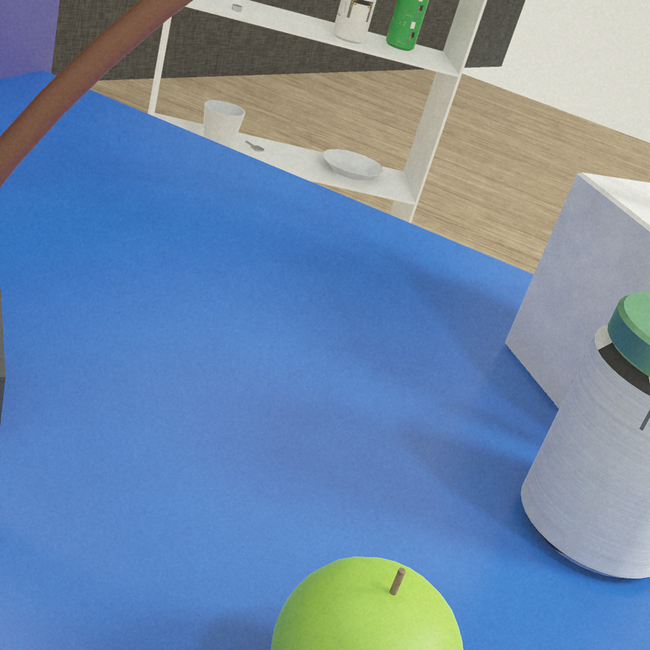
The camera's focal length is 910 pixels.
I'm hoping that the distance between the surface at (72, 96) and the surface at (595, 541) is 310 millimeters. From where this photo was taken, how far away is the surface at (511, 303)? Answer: 661 millimeters
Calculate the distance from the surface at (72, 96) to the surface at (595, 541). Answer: 300 millimeters
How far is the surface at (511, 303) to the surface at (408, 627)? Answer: 405 millimeters
